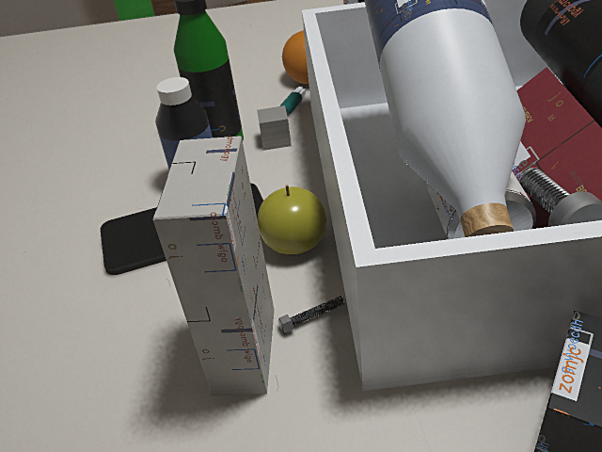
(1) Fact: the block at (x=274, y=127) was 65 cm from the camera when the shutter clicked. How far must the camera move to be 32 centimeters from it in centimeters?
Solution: Going by the figure you gave, it's 33 centimeters.
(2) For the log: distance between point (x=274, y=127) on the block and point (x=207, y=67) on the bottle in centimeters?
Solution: 9.5 centimeters
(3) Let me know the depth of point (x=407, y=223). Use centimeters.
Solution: Depth: 54.4 centimeters.
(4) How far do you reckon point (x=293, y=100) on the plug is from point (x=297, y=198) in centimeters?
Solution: It comes to 25.2 centimeters.
